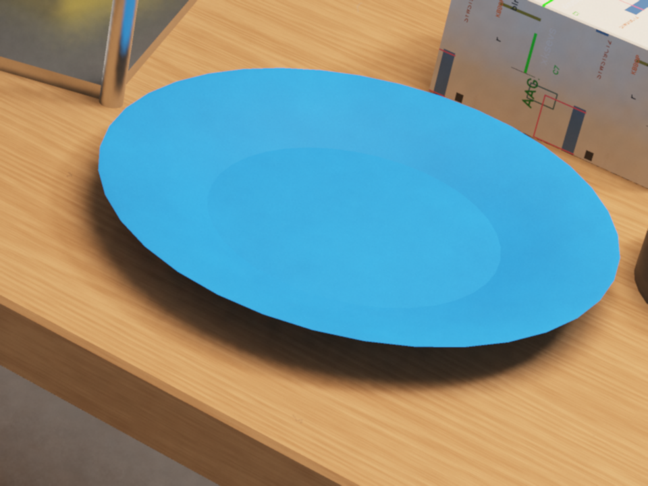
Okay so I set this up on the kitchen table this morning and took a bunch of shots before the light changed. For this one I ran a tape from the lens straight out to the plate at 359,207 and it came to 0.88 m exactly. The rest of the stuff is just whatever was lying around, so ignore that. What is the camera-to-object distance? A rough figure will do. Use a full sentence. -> The distance from the camera to the plate at 359,207 is 0.88 m.
